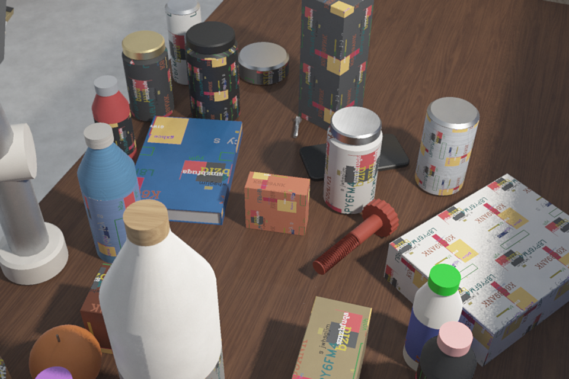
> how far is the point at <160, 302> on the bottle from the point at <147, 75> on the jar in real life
approx 0.57 m
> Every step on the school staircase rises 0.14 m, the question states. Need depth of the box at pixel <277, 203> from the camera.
Somewhere near 0.86 m.
